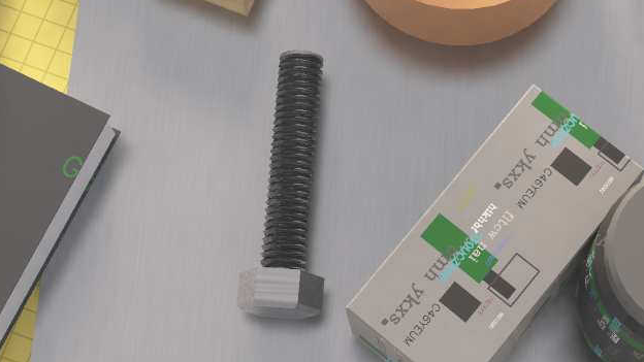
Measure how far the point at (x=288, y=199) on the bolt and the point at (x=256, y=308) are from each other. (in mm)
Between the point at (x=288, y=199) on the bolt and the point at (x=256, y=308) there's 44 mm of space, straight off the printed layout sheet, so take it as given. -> 44 mm
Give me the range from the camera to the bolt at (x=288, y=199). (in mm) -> 650 mm
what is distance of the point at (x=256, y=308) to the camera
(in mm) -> 642 mm
